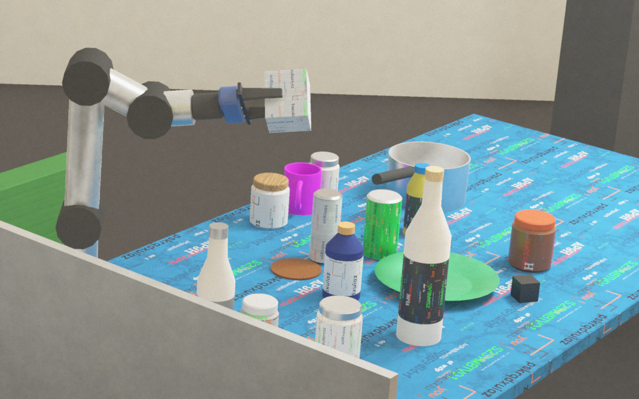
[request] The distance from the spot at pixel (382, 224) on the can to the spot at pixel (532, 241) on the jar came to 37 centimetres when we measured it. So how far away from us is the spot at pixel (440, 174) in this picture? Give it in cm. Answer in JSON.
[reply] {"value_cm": 341}
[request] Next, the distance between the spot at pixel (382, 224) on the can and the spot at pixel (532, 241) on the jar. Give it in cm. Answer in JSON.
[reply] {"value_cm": 37}
